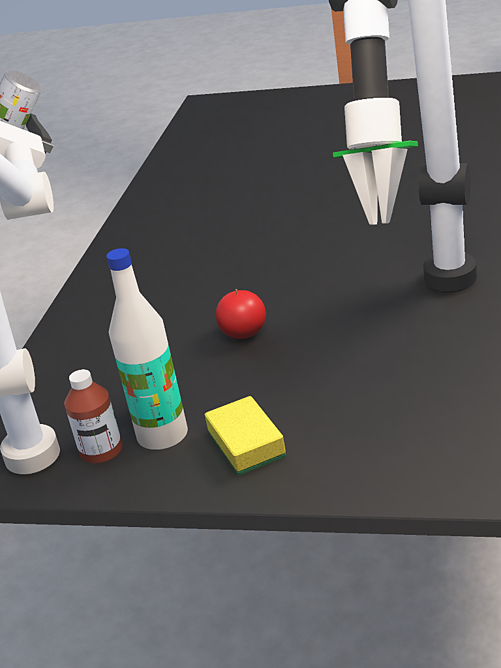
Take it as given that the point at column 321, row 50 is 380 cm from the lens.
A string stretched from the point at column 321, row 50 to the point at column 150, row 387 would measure 293 cm.
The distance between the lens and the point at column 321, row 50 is 380 cm.
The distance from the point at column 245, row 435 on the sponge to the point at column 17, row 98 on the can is 54 cm.
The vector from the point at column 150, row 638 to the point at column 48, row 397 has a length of 53 cm.
